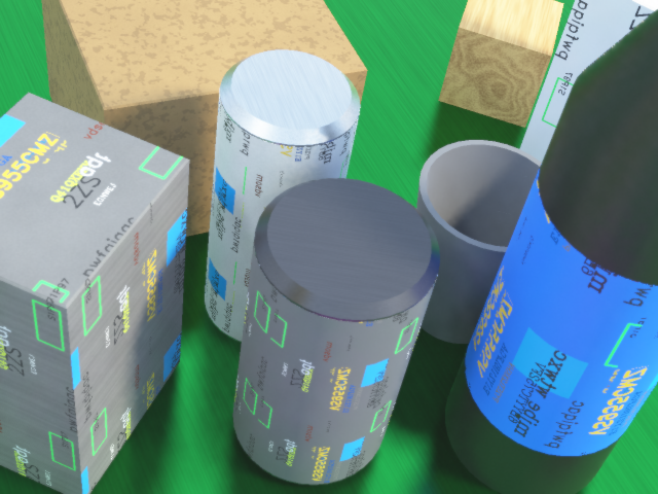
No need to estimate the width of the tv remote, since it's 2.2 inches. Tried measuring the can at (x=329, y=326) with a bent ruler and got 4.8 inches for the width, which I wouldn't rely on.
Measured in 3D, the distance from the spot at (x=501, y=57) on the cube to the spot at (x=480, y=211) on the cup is 4.8 inches.
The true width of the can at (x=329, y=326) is 2.5 inches.
